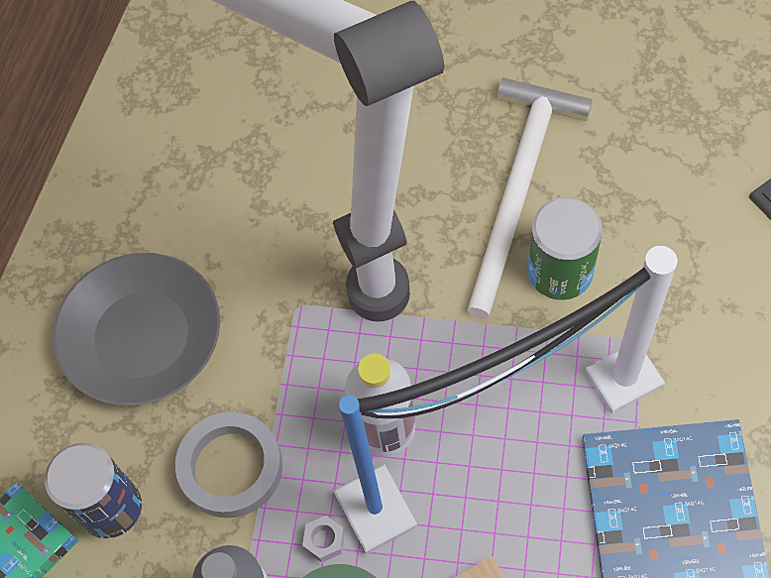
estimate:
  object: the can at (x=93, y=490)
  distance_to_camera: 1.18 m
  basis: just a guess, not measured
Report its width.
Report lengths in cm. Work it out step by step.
Depth ≈ 121.5 cm
Edges: (69, 515), (118, 466)
Size in pixels = √((118 - 69)² + (515 - 466)²) = 69 px
Focal length ≈ 1270 px
True size = depth × size in pixels / focal length = 121.5 × 69 / 1270 = 6.6 cm
